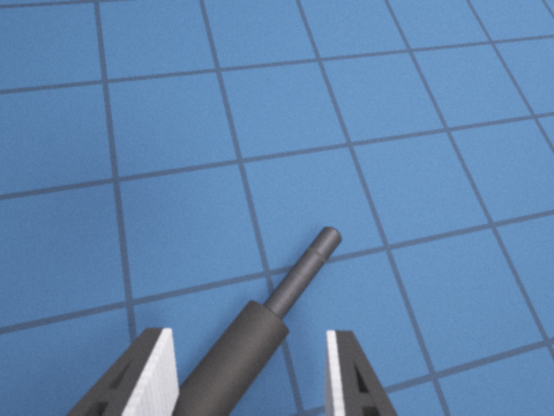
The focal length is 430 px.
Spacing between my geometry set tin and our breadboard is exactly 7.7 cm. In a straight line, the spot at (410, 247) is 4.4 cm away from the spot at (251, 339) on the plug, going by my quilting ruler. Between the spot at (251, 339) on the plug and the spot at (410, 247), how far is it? 4.4 cm
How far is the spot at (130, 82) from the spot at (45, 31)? 2.7 cm
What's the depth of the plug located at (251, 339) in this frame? 7.6 cm
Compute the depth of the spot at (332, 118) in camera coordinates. 11.1 cm
